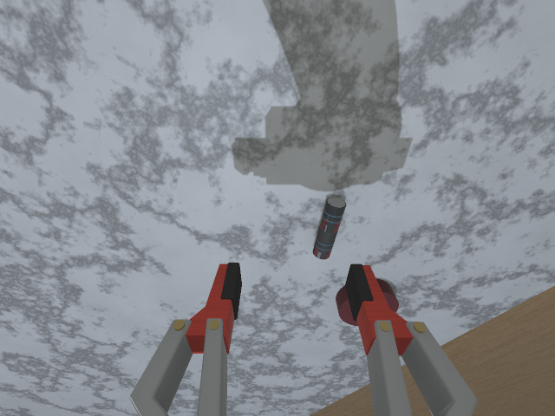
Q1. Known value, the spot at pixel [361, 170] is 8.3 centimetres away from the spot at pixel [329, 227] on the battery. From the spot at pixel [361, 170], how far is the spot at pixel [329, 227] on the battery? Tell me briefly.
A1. Straight line: 8.3 centimetres.

